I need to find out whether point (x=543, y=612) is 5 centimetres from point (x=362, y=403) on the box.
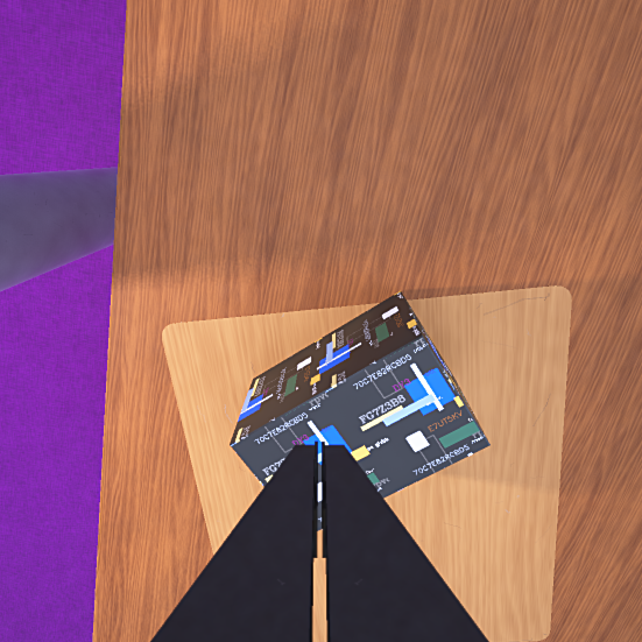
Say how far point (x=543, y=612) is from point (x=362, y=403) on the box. Just about 29.4 centimetres.
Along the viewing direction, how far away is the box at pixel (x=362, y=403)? The box at pixel (x=362, y=403) sits about 23.8 centimetres away.
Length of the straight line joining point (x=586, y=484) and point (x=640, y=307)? It comes to 13.5 centimetres.
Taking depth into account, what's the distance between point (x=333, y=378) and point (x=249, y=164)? About 13.4 centimetres.
